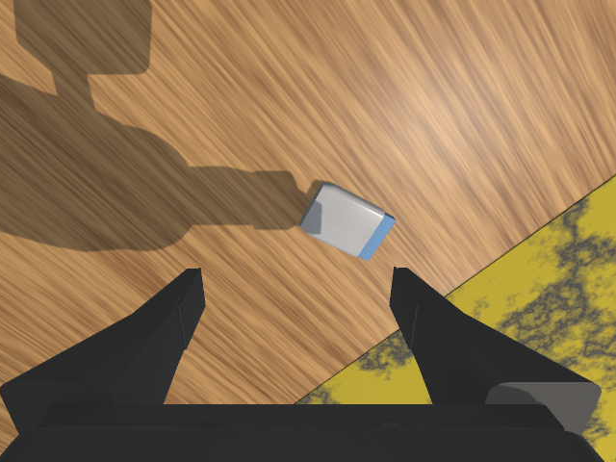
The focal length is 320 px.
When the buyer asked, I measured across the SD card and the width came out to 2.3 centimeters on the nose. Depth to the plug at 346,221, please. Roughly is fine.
~18 centimeters
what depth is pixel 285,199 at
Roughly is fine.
~19 centimeters
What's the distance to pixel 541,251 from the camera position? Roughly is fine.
~21 centimeters
